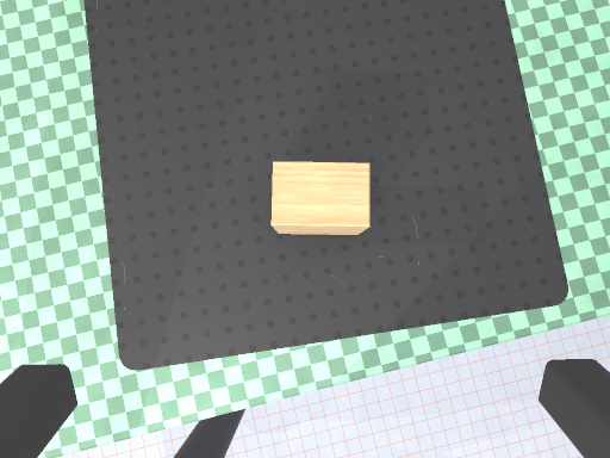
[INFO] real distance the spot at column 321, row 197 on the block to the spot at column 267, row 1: 23.5 cm
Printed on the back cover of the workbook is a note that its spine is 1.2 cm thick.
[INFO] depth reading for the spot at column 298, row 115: 37.1 cm
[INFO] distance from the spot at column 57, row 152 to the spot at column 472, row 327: 43.2 cm
